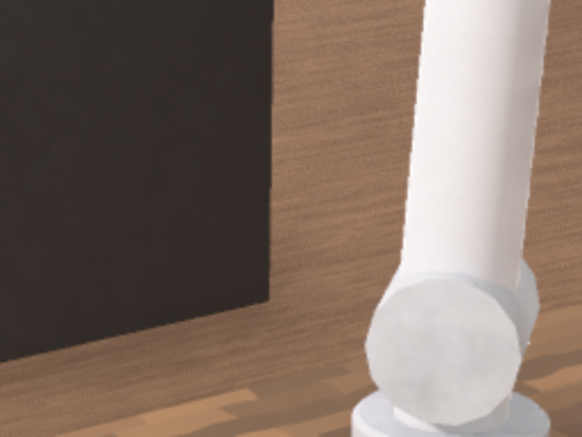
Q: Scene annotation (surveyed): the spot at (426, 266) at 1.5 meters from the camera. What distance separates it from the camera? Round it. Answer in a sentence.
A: The stated value is 1.5 meters.
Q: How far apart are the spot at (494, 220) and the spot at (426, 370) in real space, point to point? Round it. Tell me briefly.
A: 0.1 meters
